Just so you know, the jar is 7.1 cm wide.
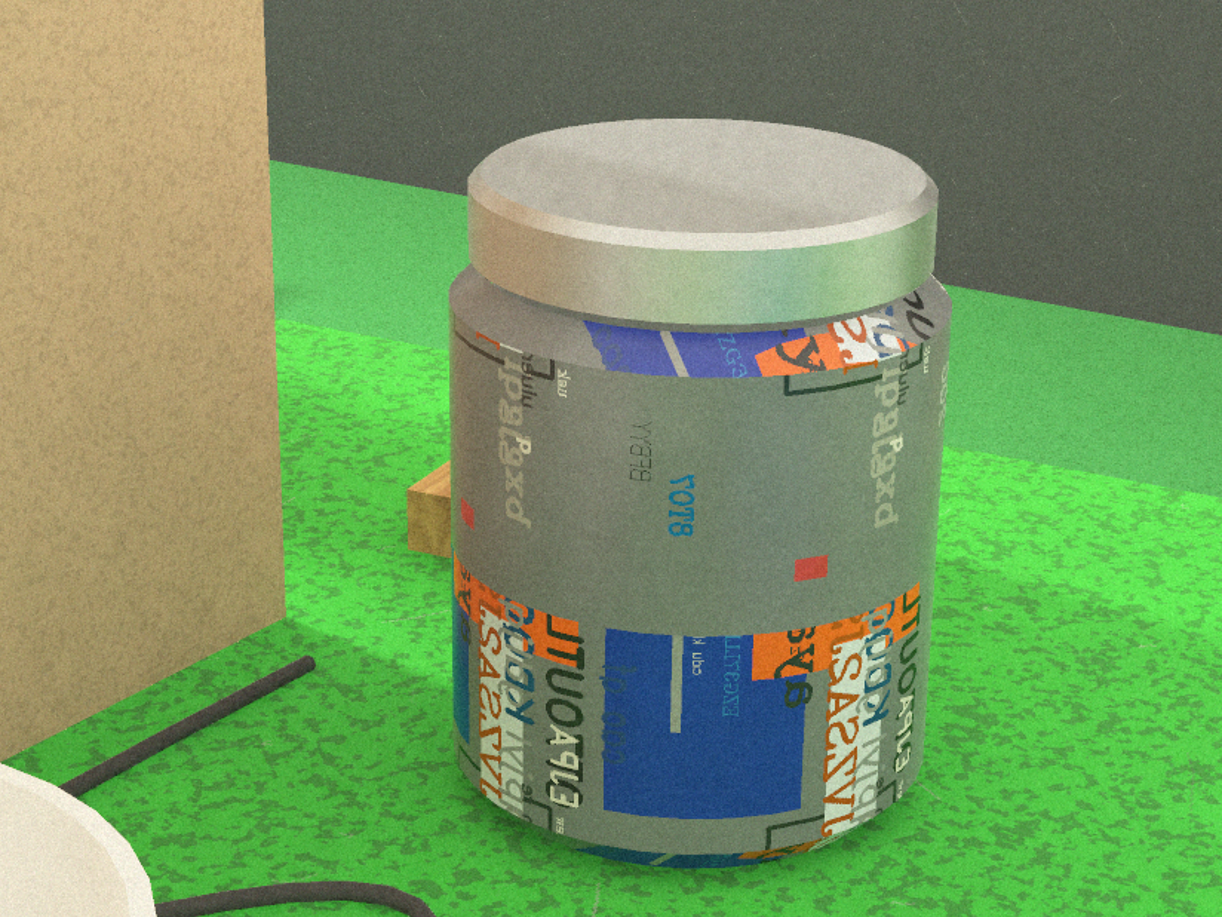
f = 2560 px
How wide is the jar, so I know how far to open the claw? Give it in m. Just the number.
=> 0.071
